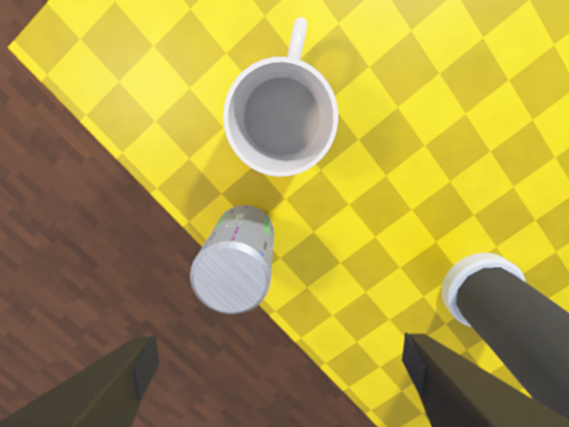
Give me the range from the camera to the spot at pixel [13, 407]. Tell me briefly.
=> It's 132.3 cm away.
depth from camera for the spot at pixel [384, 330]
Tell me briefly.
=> 43.4 cm, roughly.
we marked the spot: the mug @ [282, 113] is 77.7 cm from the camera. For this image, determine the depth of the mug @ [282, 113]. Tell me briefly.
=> That's 77.7 cm.
